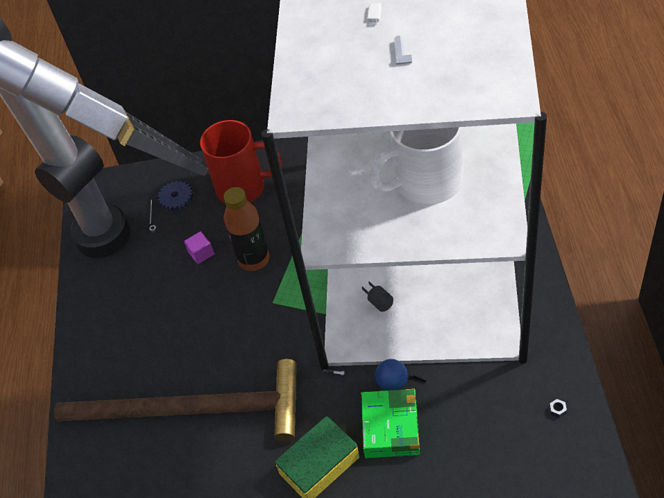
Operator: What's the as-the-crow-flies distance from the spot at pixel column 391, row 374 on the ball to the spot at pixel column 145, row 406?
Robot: 0.33 m
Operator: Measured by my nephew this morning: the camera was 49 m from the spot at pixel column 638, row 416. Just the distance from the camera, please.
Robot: That 49 m doesn't fit this picture. I'd estimate 1.97 m.
